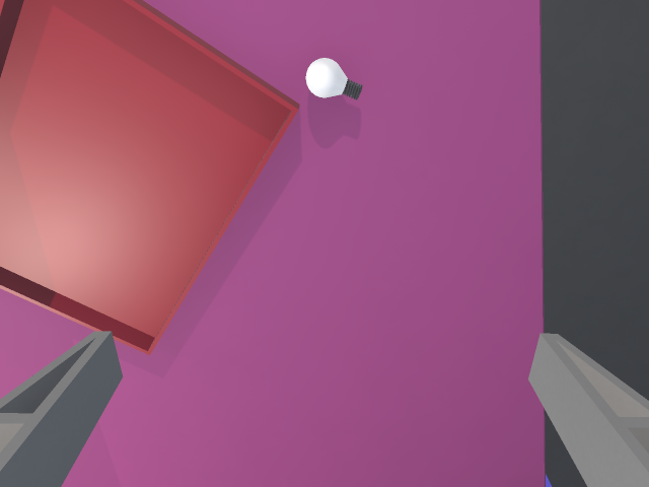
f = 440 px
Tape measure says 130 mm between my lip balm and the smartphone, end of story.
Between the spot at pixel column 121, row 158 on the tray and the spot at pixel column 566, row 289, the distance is 1313 mm.
